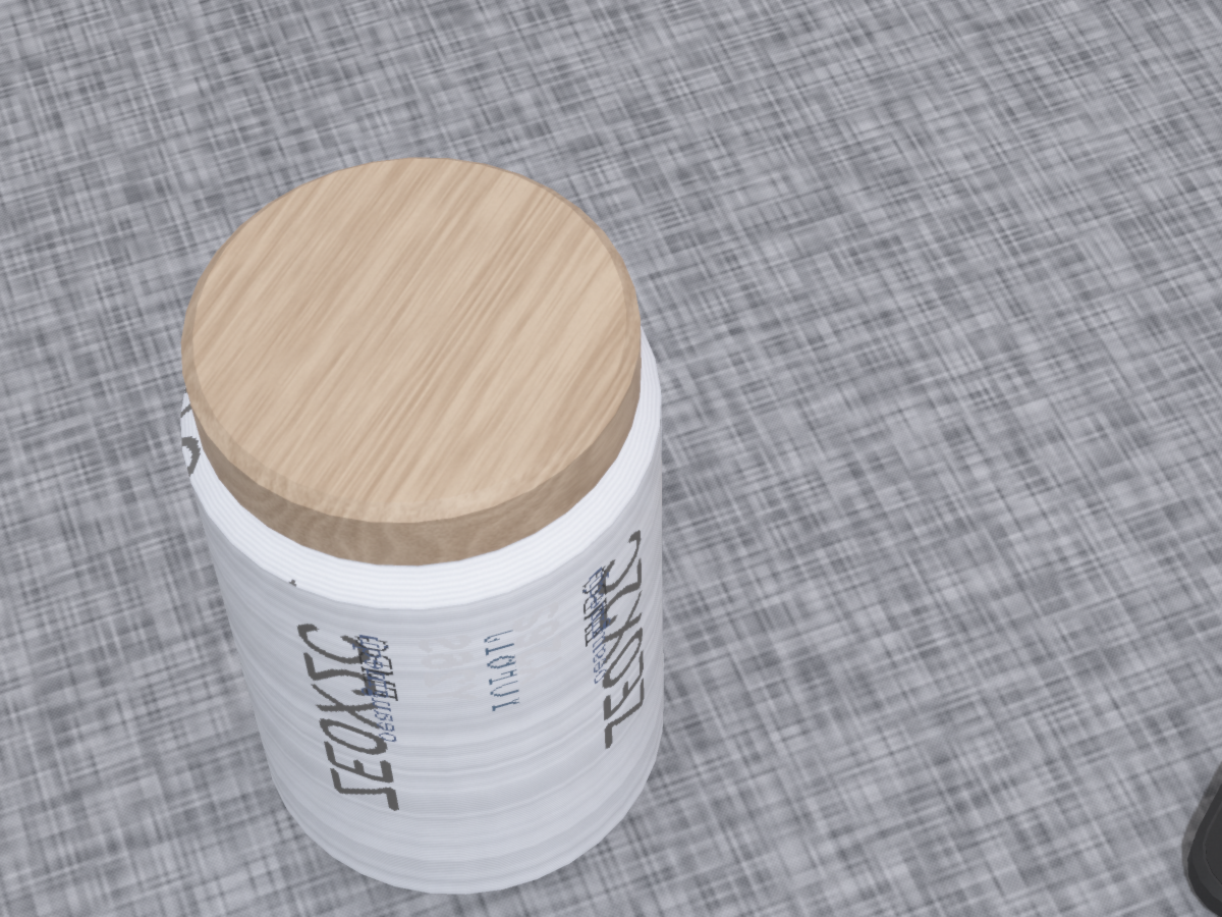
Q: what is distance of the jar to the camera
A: 35.5 cm
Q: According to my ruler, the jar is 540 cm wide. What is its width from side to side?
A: It looks closer to 7 cm, so I'd double-check that 540 cm.
